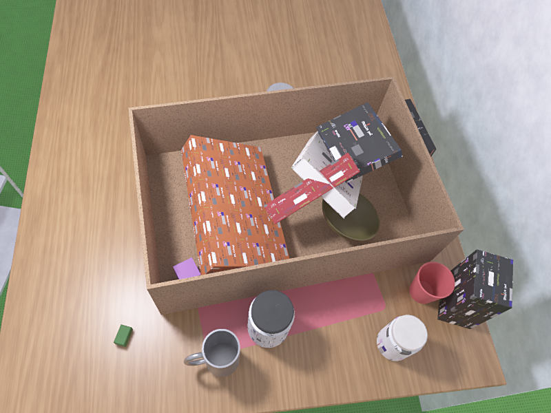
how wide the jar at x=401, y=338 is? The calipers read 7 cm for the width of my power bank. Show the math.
Distance ≈ 83.2 cm
Edge pixels: (392, 320), (410, 354)
Size in pixels = sqrt((410 - 392)^2 + (354 - 320)^2) = 38 px
Focal length ≈ 450 px
Actual size = distance * size in pixels / focal length = 83.2 * 38 / 450 = 7.0 cm
